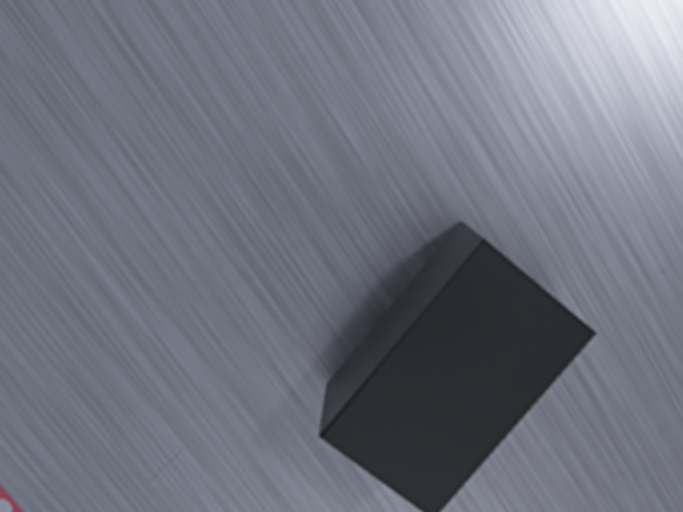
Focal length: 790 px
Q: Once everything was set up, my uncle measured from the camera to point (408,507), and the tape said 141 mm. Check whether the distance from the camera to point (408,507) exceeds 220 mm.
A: no
